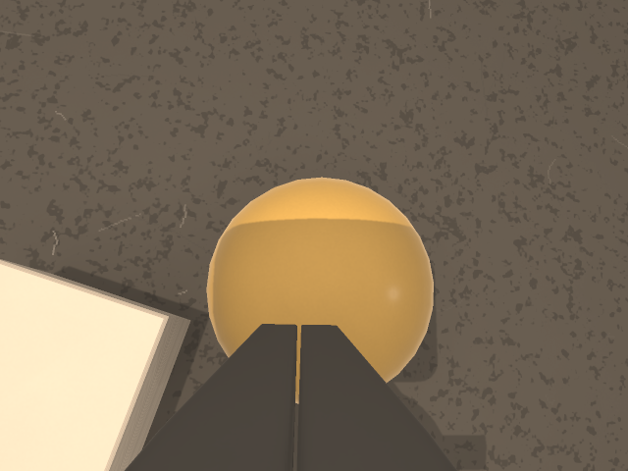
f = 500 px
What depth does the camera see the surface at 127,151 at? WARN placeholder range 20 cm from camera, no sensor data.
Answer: 18.5 cm
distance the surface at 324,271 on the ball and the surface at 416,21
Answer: 14.2 cm
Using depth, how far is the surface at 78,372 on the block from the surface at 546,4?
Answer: 23.2 cm
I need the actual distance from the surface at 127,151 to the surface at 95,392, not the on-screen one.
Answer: 9.5 cm
